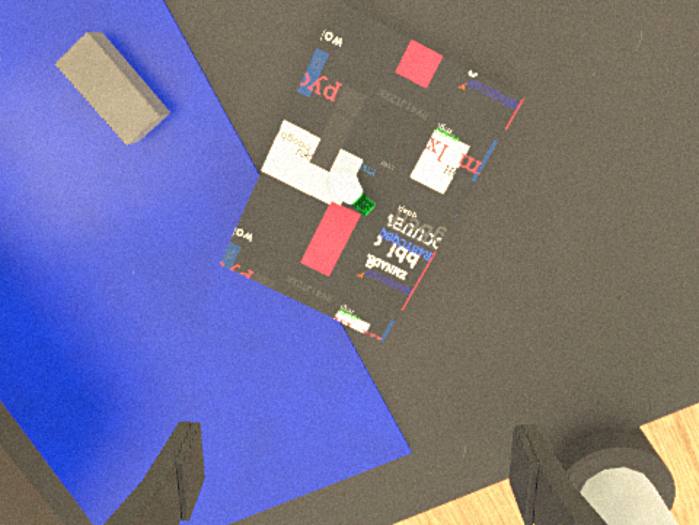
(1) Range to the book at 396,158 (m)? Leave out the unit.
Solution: 0.406
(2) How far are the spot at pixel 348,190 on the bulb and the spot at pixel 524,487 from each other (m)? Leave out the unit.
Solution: 0.263
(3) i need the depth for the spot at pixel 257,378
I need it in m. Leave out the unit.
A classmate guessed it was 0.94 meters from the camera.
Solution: 0.489
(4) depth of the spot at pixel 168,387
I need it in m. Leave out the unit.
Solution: 0.496
